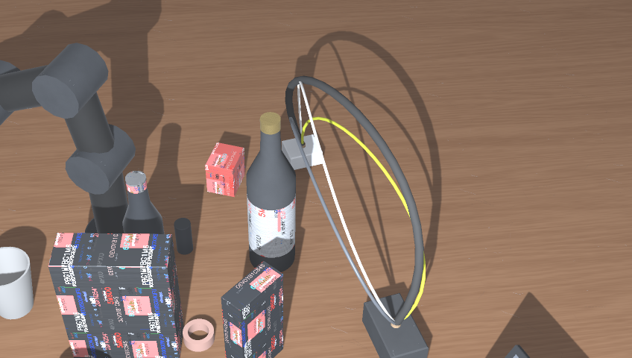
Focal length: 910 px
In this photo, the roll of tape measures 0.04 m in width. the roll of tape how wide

0.04 m

